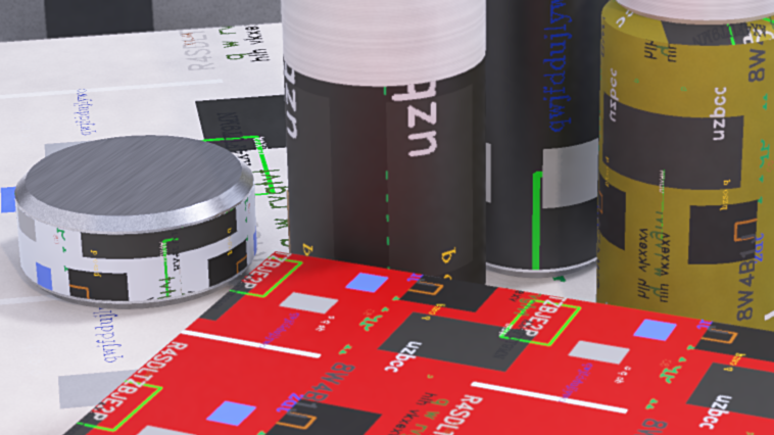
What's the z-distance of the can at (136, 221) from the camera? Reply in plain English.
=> Estimated at 77 cm.
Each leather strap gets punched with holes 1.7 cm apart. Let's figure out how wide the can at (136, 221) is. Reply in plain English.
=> About 8.4 cm.
